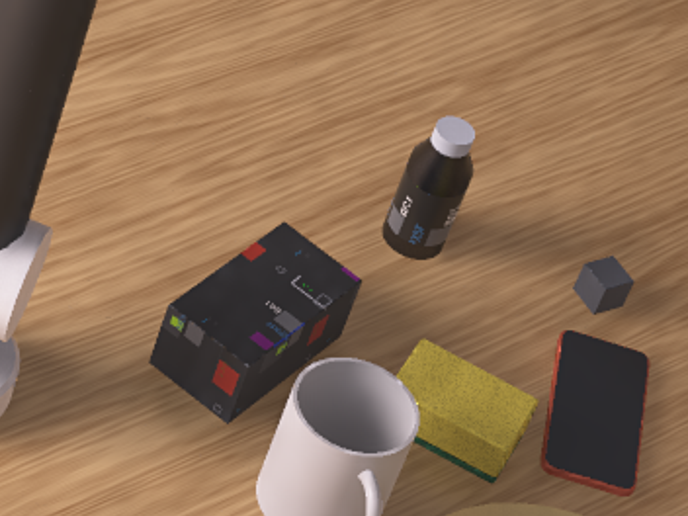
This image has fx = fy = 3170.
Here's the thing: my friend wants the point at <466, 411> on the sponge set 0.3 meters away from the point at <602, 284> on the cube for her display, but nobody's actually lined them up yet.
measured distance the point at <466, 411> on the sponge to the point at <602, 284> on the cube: 0.2 meters
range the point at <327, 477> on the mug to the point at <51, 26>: 0.4 meters
